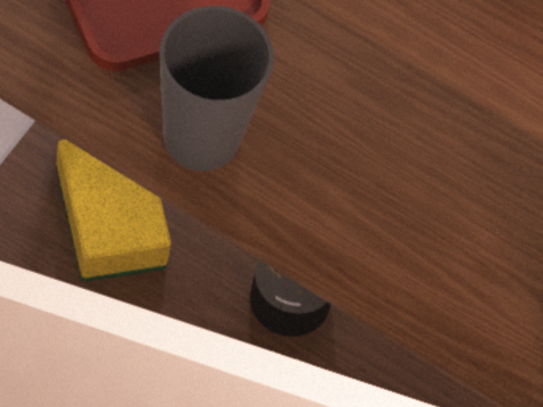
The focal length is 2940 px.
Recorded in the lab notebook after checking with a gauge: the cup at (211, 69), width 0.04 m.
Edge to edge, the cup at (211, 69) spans 0.04 m.
